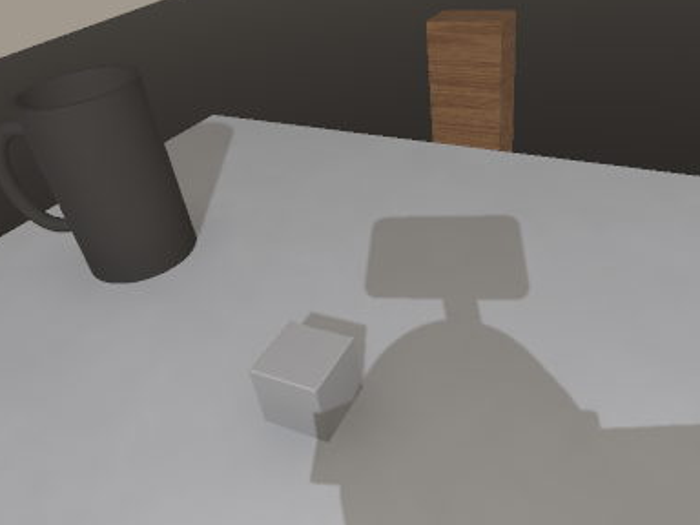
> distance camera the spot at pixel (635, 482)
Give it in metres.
0.218 m
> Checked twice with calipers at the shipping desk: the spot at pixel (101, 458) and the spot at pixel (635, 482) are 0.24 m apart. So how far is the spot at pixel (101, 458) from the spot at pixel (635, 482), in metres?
0.24 m
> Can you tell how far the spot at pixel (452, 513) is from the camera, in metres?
0.237 m
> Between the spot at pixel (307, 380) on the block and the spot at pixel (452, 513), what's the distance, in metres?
0.081 m
